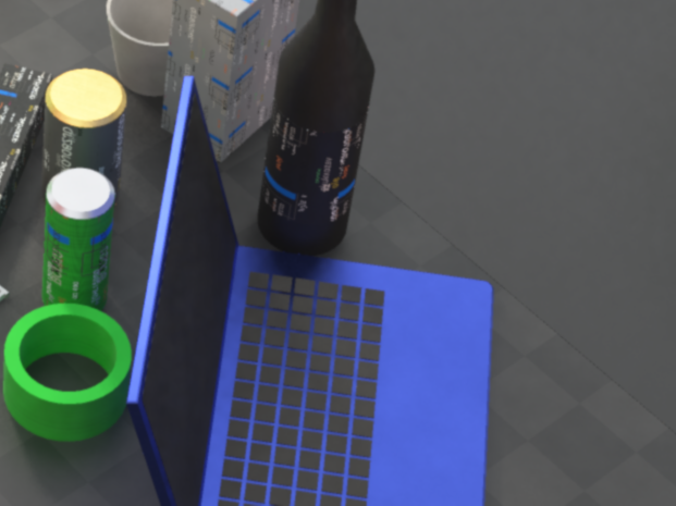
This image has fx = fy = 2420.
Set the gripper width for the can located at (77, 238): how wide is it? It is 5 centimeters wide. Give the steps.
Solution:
True size ≈ 5.0 cm, as given
No estimate is needed, so the answer is 5.0 cm.
